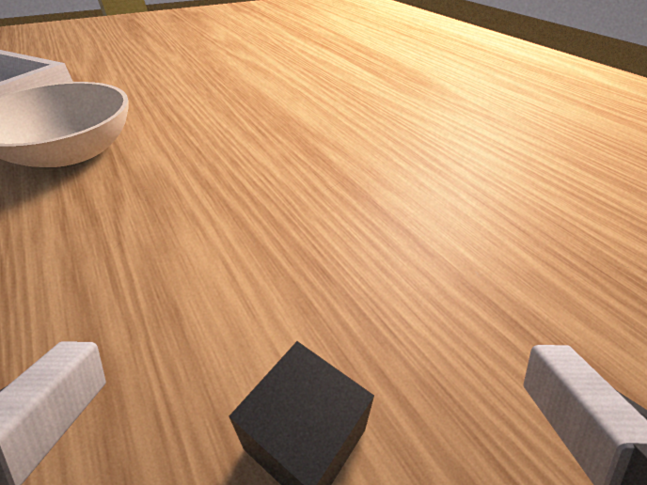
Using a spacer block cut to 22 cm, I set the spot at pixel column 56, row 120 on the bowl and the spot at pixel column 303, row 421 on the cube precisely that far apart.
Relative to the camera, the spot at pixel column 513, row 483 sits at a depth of 9 cm.
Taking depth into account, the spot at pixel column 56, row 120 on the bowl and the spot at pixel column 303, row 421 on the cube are 22 cm apart.
